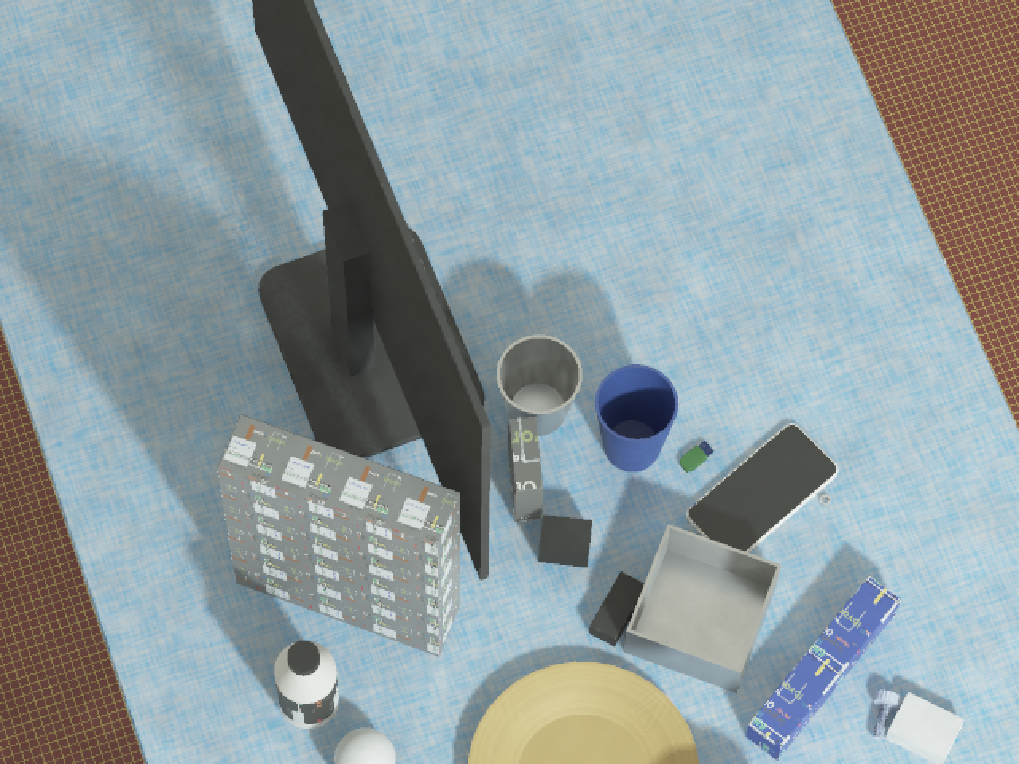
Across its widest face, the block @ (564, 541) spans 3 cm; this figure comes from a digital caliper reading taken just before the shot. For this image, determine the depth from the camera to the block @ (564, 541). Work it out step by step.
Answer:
Real size ≈ 3.0 cm, as given
Edges: (540, 538), (589, 544)
Size in the image = √((589 − 540)² + (544 − 538)²) = 49 px
Focal length ≈ 3780 px
Depth = focal length × real size ÷ size in the image = 3780 × 3.0 ÷ 49 = 231.4 cm
